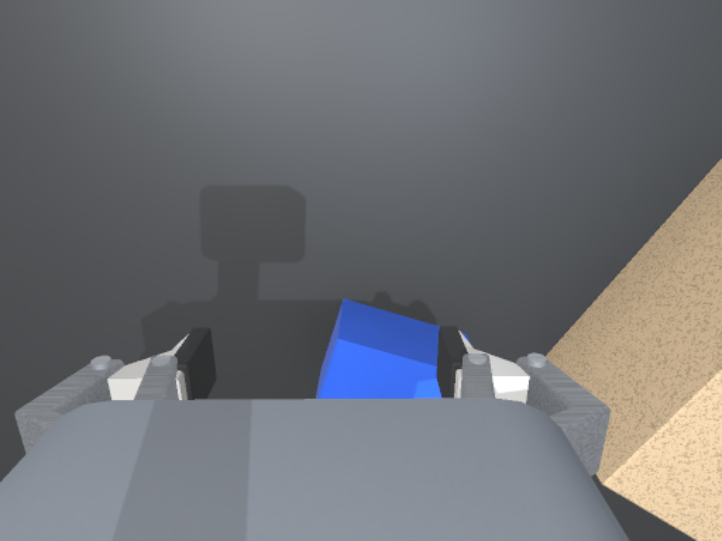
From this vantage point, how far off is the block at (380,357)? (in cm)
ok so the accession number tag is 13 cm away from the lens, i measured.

About 21.8 cm

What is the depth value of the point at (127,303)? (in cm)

About 26.6 cm

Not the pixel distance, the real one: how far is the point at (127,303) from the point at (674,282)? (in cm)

About 27.1 cm

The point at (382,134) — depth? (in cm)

About 23.4 cm

